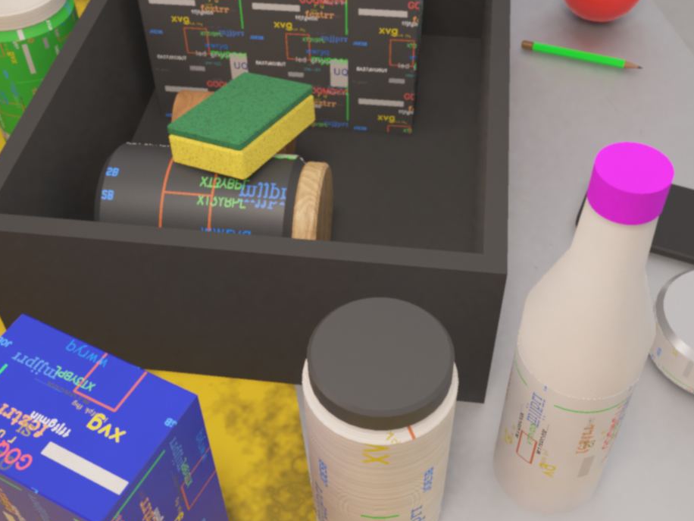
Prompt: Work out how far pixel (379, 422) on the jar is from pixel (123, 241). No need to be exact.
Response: 0.18 m

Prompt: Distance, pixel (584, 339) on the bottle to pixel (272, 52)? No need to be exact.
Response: 0.38 m

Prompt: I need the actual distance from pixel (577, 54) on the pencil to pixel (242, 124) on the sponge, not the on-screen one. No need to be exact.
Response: 0.37 m

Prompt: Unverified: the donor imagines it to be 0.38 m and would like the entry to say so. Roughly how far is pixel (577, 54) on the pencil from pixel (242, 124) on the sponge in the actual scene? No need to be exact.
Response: 0.37 m

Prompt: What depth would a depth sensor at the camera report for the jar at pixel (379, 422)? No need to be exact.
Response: 0.38 m

